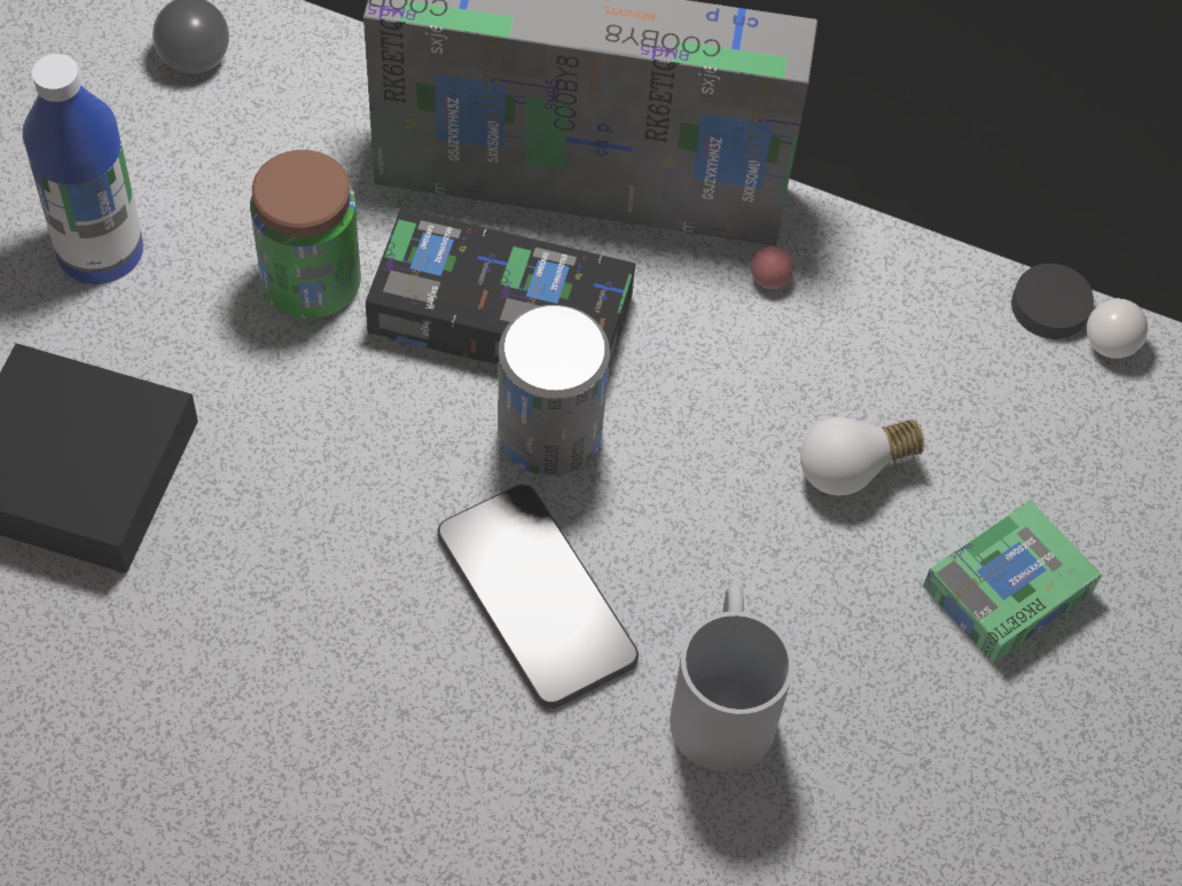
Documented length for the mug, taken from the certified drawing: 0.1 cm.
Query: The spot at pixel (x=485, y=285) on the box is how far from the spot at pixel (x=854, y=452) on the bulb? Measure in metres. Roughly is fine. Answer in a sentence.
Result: The distance is about 0.3 metres.
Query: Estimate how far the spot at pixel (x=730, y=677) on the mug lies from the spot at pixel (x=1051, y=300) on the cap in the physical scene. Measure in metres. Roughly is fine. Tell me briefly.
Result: Just about 0.4 metres.
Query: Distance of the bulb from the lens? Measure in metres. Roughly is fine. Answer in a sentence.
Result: I'd estimate 1.5 metres.
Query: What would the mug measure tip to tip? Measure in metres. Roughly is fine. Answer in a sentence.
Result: About 0.1 metres, going by the photo. Is 0.1 cm a typo?
